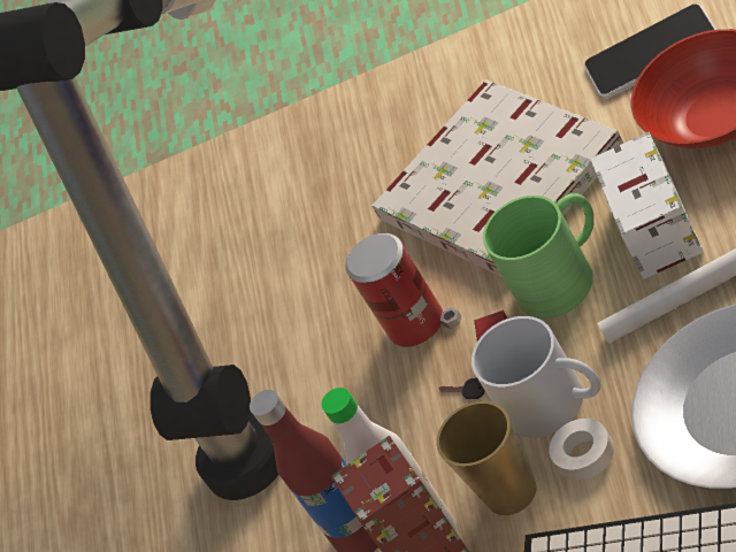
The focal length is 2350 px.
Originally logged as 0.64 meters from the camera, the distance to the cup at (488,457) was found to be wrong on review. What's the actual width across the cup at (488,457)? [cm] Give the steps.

Depth ≈ 227.9 cm
Opposite edges: (464, 482), (516, 434)
Span in pixels = sqrt((516 - 464)^2 + (482 - 434)^2) = 71 px
Real span = depth * span in pixels / focal length = 227.9 * 71 / 2350 = 6.9 cm
